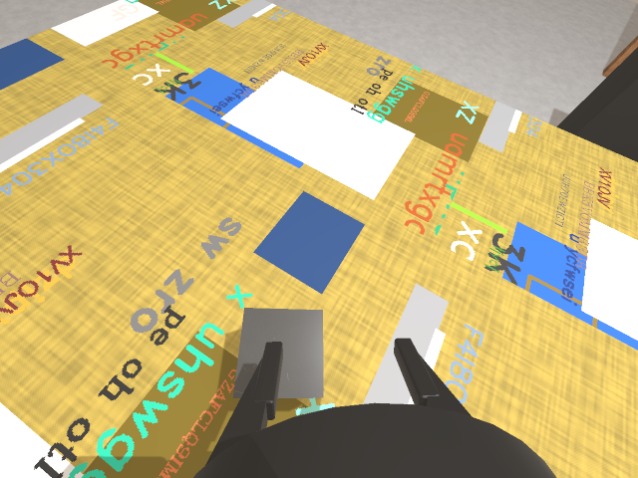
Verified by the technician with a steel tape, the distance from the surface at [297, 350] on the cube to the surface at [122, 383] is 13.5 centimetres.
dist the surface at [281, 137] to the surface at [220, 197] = 10.9 centimetres
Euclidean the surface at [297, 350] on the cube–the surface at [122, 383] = 13.5 centimetres
